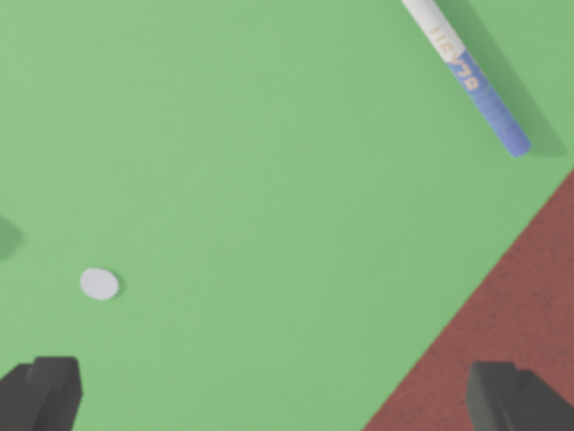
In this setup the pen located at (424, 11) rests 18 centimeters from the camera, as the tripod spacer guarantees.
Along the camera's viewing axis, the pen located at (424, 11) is 18 centimeters out.
